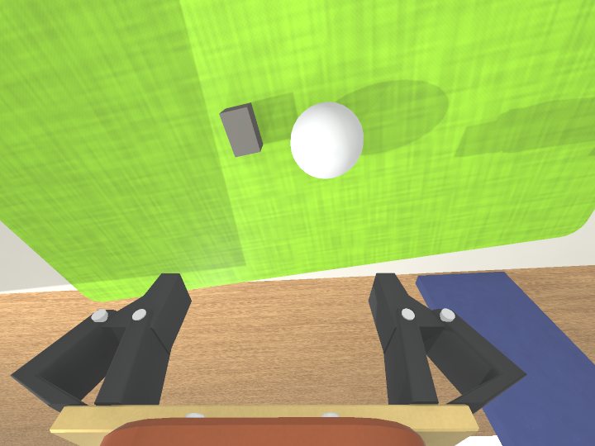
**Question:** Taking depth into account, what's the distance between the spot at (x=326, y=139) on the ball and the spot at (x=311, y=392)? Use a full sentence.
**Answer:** From the spot at (x=326, y=139) on the ball to the spot at (x=311, y=392) it is 285.7 centimetres.

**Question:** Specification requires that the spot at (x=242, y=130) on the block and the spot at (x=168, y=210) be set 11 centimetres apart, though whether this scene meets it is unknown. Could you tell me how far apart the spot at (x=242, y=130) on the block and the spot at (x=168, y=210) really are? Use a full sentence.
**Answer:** Going straight from the spot at (x=242, y=130) on the block to the spot at (x=168, y=210) covers 11.3 centimetres.

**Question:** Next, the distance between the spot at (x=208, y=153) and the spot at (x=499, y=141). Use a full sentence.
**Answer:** As the crow flies, the spot at (x=208, y=153) to the spot at (x=499, y=141) is 23.3 centimetres.

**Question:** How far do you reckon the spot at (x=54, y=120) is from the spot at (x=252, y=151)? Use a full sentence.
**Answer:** A straight line from the spot at (x=54, y=120) to the spot at (x=252, y=151) would be 14.8 centimetres long.

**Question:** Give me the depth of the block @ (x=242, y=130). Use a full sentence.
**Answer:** The distance from the camera to the block @ (x=242, y=130) is 16.3 centimetres.

